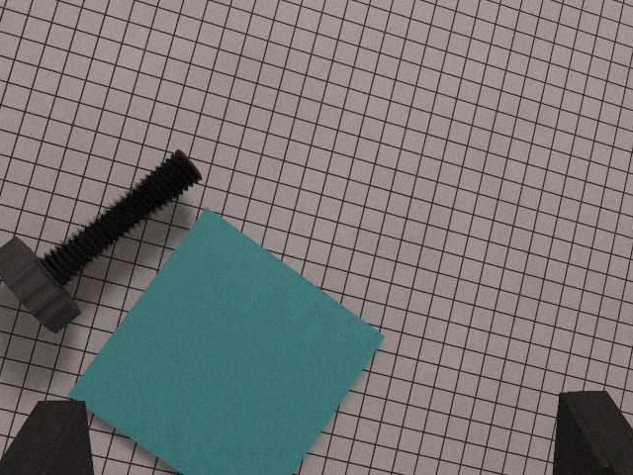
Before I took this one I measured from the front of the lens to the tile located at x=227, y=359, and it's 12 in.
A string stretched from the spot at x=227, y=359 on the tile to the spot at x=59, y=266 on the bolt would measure 3 in.
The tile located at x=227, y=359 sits 12 in from the camera.
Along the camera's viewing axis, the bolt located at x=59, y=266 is 11 in out.
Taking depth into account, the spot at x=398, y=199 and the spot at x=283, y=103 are 2 in apart.
